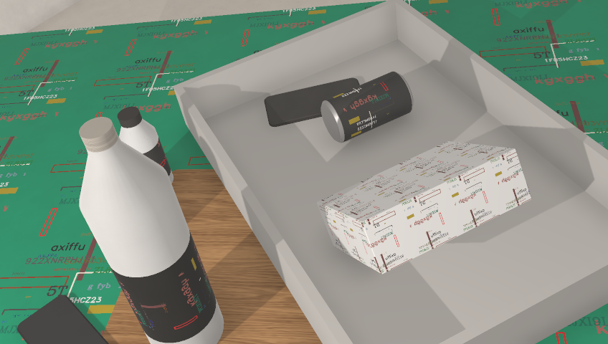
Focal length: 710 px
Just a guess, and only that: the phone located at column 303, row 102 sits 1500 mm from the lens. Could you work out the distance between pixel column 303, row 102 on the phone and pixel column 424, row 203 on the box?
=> 401 mm
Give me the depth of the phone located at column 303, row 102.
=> 1108 mm
